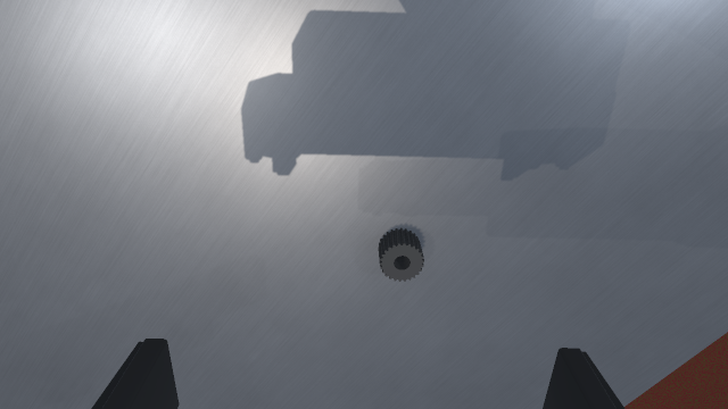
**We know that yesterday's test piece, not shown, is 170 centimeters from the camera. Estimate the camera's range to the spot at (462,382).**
29.1 centimeters

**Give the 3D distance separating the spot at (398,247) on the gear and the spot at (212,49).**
12.6 centimeters

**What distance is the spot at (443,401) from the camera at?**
29.8 centimeters

